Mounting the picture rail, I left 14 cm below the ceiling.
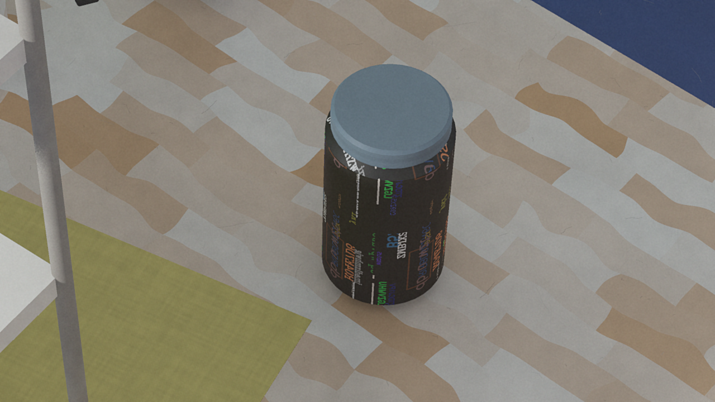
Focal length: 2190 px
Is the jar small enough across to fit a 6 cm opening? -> no
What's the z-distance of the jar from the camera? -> 120 cm
